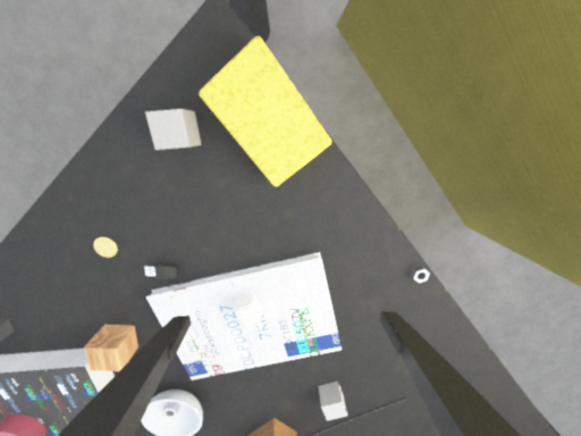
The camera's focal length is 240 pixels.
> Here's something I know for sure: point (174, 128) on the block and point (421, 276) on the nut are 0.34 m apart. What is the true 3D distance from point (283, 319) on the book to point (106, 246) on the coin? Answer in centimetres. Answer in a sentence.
I get 24.2 cm.
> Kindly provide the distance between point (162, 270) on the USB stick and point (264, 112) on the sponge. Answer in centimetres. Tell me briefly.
22.7 cm
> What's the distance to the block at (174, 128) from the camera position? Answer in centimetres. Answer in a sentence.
That's 22.1 cm.
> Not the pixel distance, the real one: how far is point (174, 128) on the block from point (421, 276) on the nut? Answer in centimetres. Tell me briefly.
Straight line: 34 cm.
